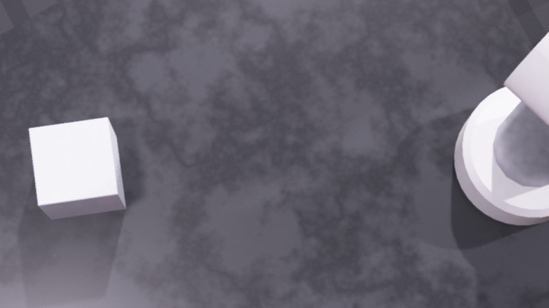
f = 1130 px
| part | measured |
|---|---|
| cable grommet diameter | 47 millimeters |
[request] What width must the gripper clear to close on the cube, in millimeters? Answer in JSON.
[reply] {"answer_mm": 49}
